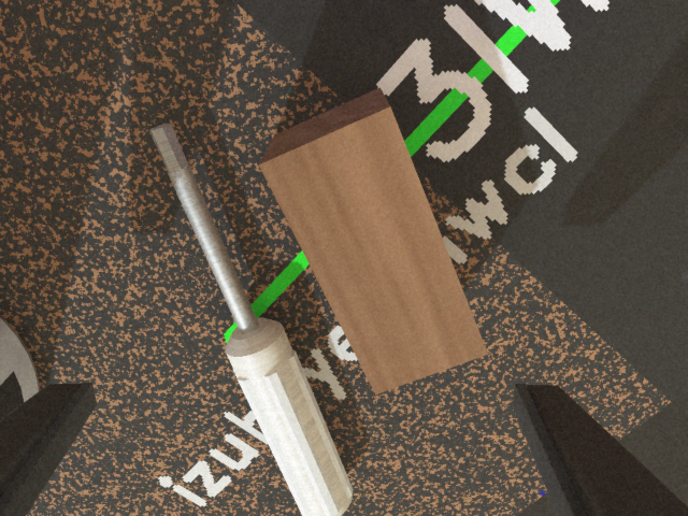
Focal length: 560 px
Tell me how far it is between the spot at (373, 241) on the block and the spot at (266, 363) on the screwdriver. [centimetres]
4.7

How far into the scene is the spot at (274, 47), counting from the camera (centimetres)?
12.6

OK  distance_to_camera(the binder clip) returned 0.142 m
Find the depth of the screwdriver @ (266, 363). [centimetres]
14.1

